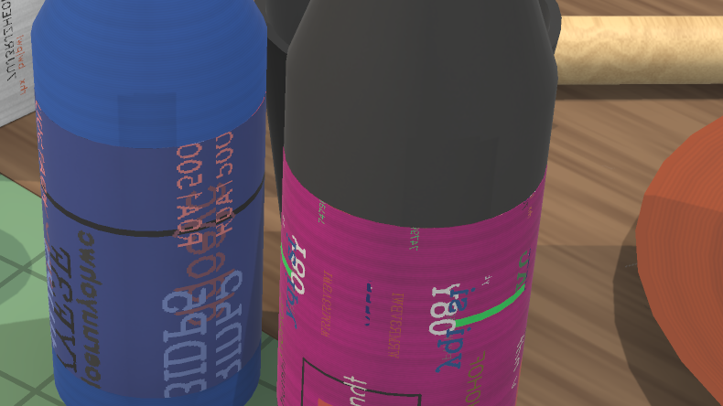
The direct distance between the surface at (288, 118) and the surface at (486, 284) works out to 5.7 centimetres.
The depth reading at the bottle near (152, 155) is 43.6 centimetres.
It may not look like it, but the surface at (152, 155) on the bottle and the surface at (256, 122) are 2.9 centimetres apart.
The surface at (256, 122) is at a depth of 42.3 centimetres.
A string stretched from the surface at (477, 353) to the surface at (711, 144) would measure 19.7 centimetres.
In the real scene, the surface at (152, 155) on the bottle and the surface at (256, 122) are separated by 2.9 centimetres, point to point.
